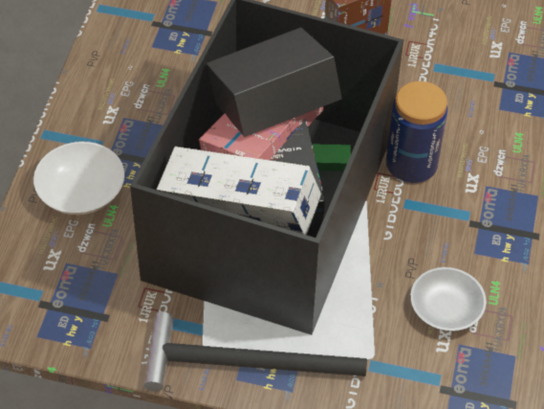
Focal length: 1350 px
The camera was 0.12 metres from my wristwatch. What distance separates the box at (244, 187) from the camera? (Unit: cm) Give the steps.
Actual size ≈ 20.8 cm
Edges: (170, 159), (316, 203)
Apparent size = √((316 − 170)² + (203 − 159)²) = 152 px
Distance from the camera = focal length × actual size ÷ apparent size = 1350 × 20.8 ÷ 152 = 184.7 cm
